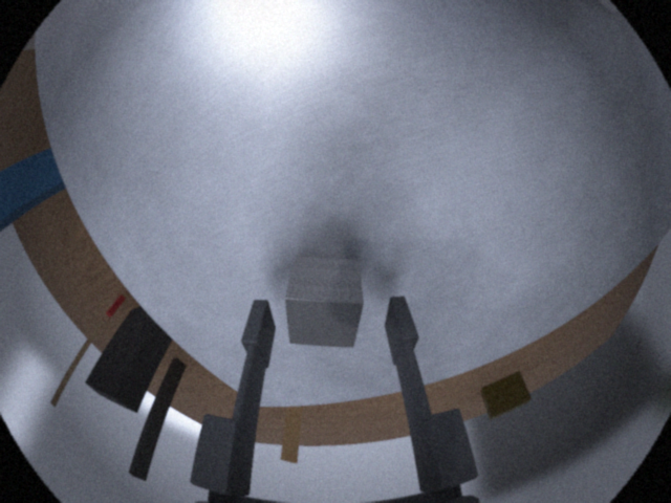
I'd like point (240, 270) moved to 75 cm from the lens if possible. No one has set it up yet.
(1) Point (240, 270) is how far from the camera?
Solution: ~14 cm
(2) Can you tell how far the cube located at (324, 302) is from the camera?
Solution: ~10 cm
